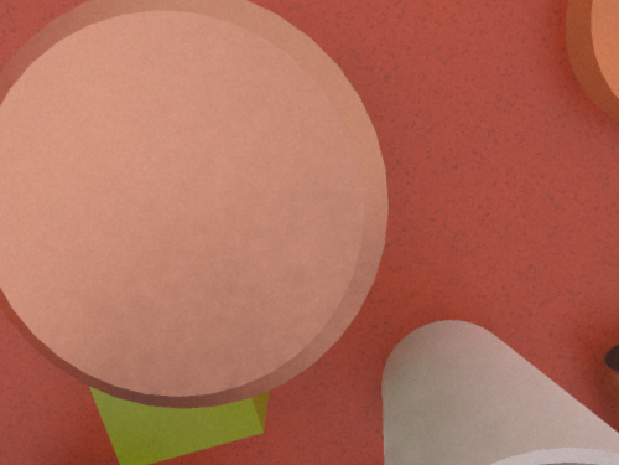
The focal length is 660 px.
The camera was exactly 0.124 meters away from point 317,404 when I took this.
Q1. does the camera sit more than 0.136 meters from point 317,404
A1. No.

